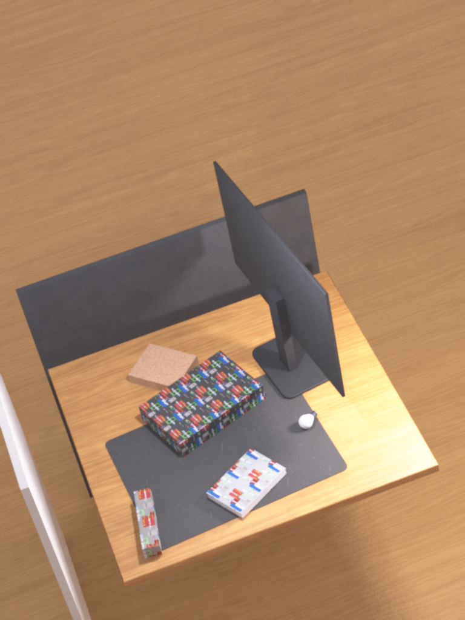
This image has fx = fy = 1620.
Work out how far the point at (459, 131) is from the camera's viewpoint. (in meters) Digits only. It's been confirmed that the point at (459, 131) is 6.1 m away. 6.1
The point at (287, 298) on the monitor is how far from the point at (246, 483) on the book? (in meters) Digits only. 0.48
